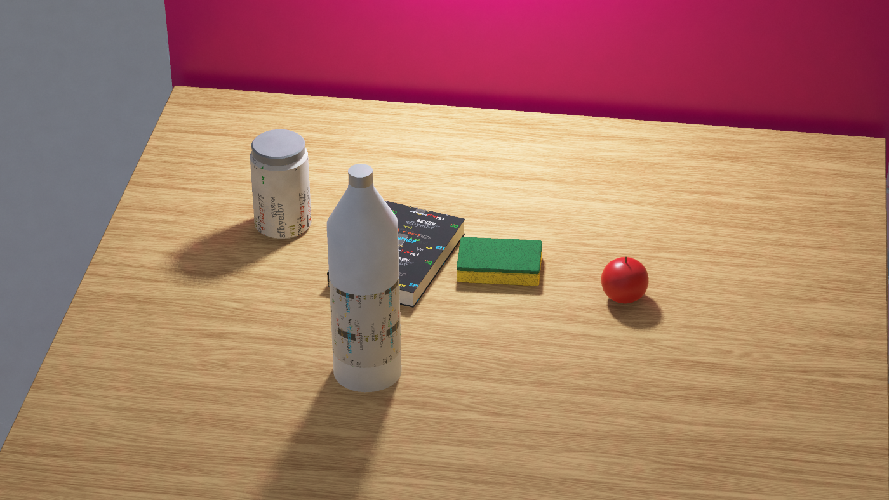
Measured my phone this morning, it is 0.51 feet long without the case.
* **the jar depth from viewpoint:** 10 feet
